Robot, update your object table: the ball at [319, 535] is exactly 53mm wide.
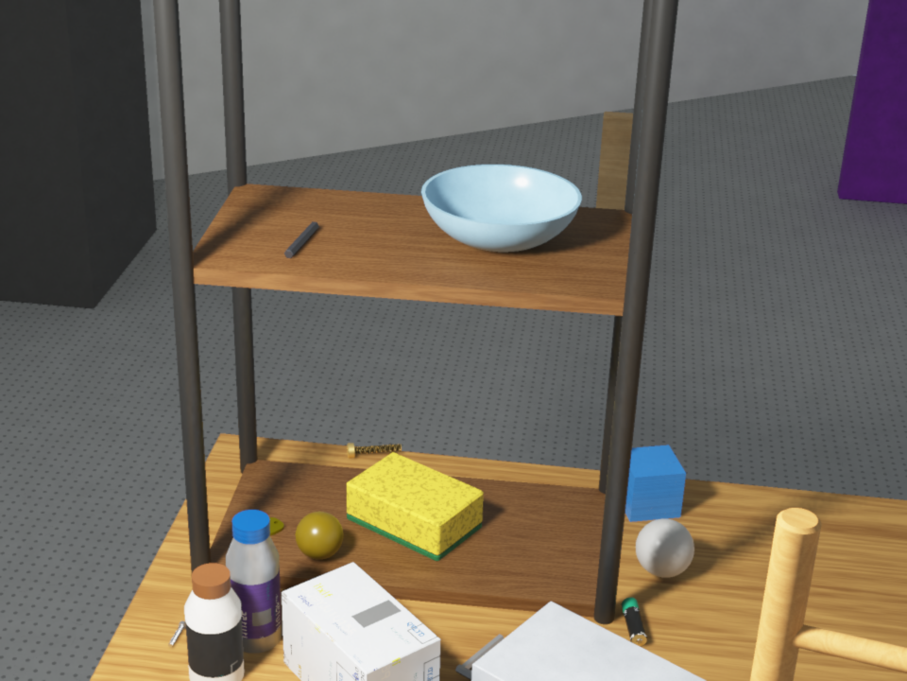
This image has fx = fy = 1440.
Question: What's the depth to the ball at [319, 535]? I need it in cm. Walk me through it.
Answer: Real size: about 5.3 cm, as given
Edges: (296, 535), (342, 535)
Size in pixels = 342 - 296 = 46 px
Depth = focal length * real size / size in pixels = 1440 * 5.3 / 46 = 165.9 cm
